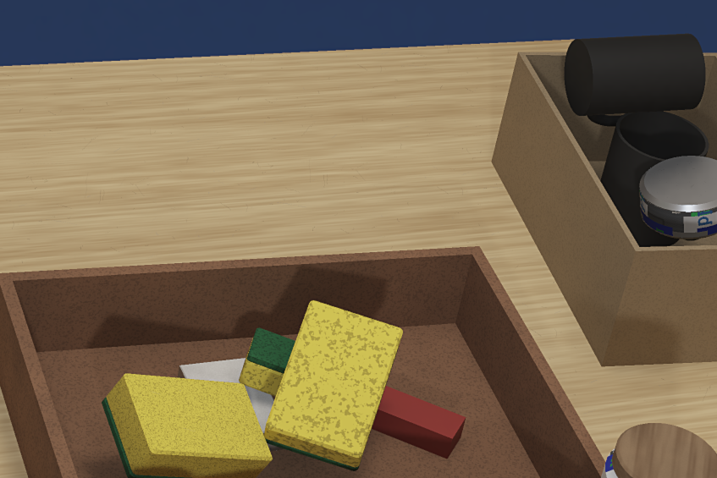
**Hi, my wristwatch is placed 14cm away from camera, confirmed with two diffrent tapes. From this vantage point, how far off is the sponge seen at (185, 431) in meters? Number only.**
1.66

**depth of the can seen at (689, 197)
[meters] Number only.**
1.95

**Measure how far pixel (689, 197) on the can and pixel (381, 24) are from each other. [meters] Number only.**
2.31

